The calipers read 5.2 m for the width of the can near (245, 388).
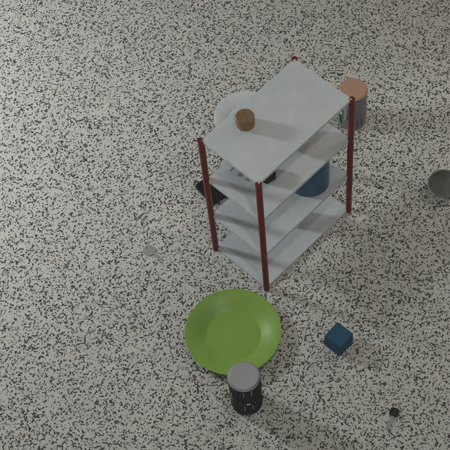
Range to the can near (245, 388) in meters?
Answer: 2.5 m
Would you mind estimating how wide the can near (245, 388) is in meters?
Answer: 5.2 m can't be right. It looks like about 0.06 m.
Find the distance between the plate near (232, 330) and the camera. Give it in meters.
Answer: 2.7 m
